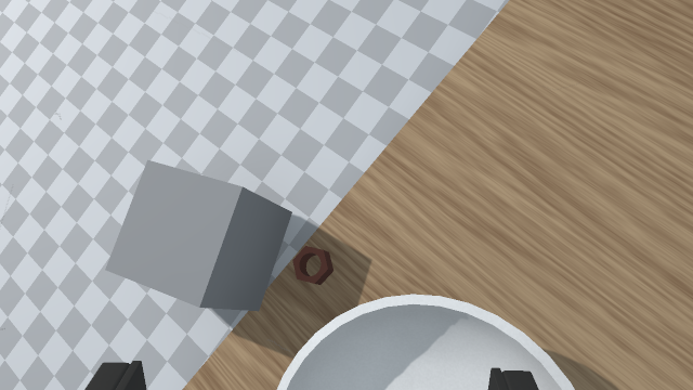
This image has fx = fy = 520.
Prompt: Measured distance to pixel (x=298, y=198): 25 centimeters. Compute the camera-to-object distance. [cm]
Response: According to the information above, 25 centimetres.

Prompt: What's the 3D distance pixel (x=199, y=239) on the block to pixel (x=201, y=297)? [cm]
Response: Straight line: 2.2 centimetres.

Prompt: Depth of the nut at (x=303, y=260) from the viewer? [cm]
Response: 23.3 centimetres.

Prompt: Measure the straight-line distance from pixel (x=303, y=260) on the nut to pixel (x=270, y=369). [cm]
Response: Straight line: 5.1 centimetres.

